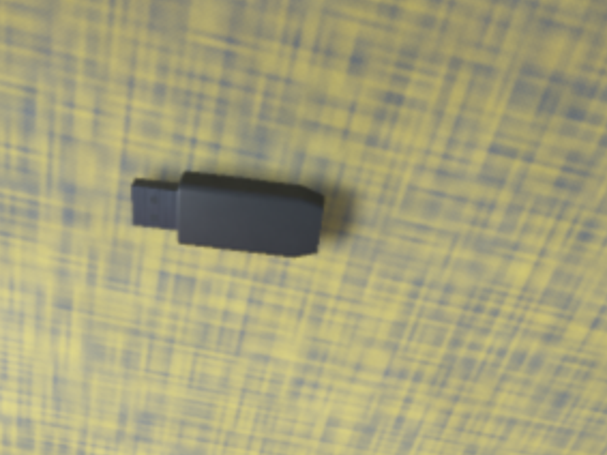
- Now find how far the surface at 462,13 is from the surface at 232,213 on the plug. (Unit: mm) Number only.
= 73
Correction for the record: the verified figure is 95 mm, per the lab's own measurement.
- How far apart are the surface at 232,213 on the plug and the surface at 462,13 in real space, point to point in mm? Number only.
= 95
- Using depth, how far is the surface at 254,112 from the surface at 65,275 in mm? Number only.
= 98
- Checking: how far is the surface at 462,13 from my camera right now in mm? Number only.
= 259
